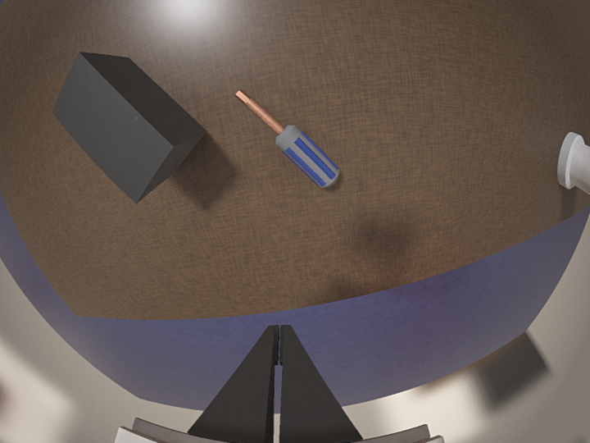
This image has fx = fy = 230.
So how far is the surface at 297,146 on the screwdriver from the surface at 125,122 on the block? 10.9 cm.
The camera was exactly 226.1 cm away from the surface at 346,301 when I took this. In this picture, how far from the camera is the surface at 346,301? 226.1 cm.
